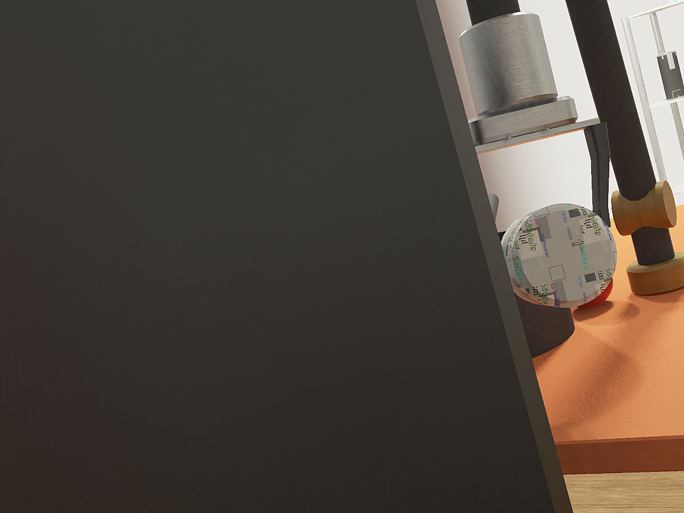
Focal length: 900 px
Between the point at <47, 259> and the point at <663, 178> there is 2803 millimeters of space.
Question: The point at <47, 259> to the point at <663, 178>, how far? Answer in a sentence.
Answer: The direct distance between the point at <47, 259> and the point at <663, 178> works out to 2803 millimeters.

